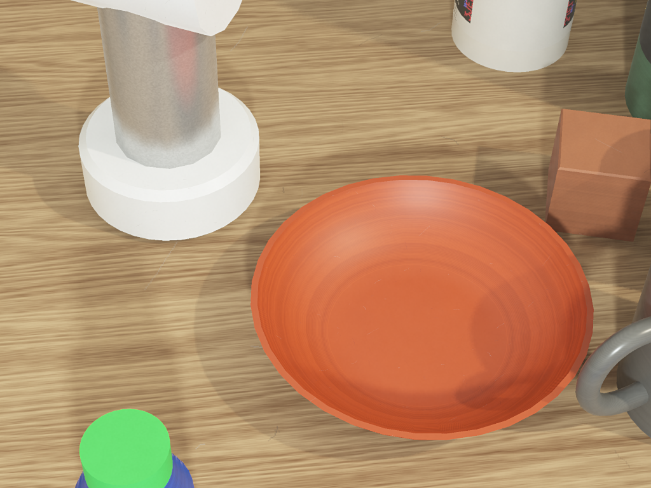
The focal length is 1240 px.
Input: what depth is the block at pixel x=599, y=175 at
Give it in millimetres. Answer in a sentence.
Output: The depth is 592 millimeters.
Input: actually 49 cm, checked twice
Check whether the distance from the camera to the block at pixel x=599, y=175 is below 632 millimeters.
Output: Yes
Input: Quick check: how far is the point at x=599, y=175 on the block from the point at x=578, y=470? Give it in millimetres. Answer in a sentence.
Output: It comes to 120 millimeters.
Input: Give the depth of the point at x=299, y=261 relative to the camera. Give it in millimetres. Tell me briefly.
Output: Depth: 485 millimeters.
